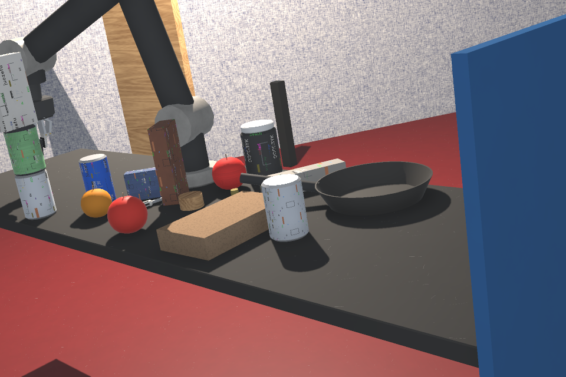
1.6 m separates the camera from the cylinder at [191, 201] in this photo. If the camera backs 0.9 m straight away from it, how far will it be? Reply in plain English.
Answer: That would be 2.5 m.
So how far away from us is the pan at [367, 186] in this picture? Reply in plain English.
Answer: It's 1.56 m away.
